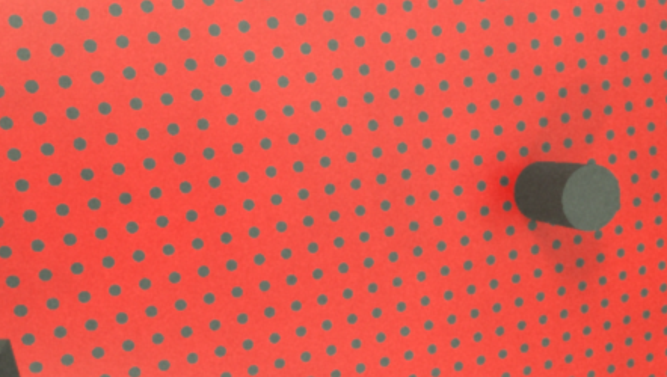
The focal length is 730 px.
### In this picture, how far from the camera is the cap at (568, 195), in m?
0.208 m

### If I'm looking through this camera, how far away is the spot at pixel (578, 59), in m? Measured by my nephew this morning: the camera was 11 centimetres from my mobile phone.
0.239 m

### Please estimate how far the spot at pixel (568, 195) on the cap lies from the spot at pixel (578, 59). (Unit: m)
0.055 m

